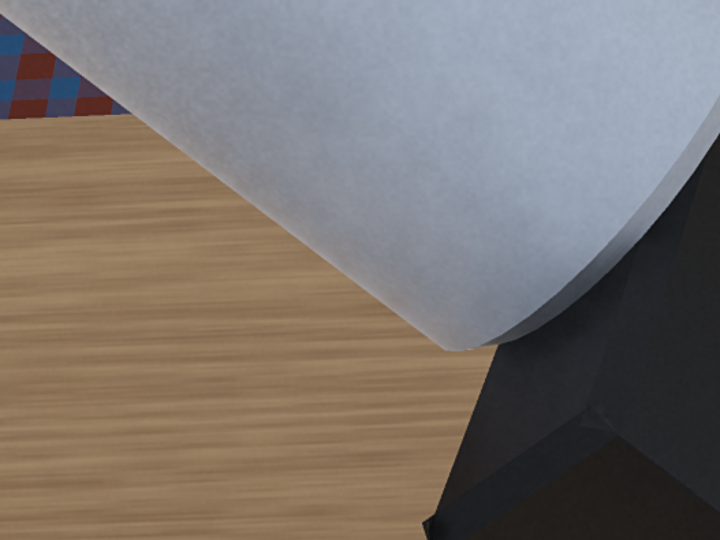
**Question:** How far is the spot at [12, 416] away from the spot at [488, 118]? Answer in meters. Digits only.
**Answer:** 0.29

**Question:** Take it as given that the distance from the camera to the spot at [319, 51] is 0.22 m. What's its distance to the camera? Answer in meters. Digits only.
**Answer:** 0.22

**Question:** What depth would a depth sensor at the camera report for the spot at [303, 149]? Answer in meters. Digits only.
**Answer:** 0.23

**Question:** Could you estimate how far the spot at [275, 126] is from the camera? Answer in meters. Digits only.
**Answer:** 0.23

